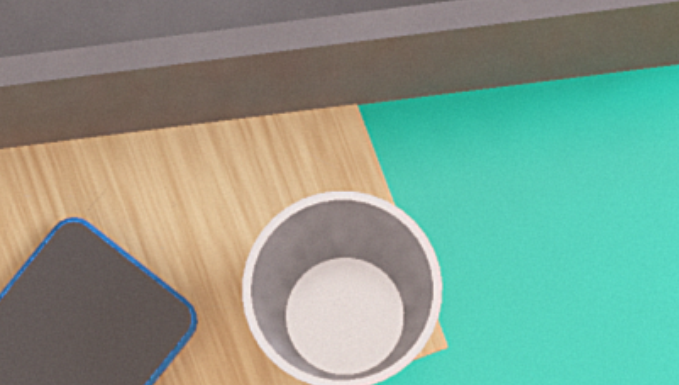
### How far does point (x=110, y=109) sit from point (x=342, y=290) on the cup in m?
0.12 metres.

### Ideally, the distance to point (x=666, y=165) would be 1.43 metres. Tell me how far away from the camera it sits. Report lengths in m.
1.47 metres.

